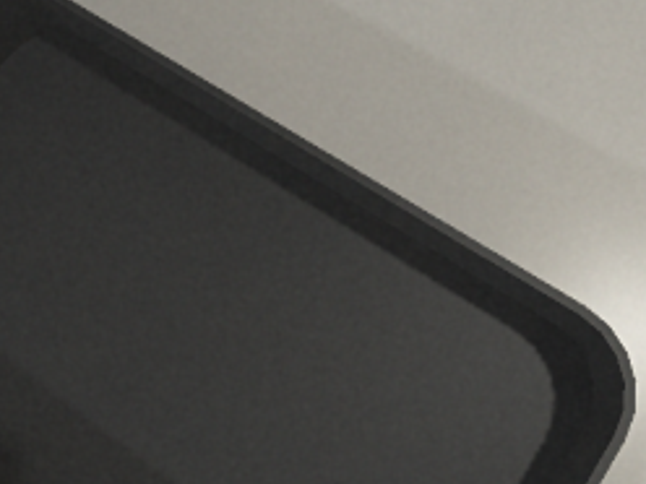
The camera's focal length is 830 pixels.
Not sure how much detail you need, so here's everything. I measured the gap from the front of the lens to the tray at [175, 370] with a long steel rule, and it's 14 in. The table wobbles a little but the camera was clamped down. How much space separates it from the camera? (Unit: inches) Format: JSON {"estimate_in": 14}
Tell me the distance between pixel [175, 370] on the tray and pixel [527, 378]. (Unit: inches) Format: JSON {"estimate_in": 5.8}
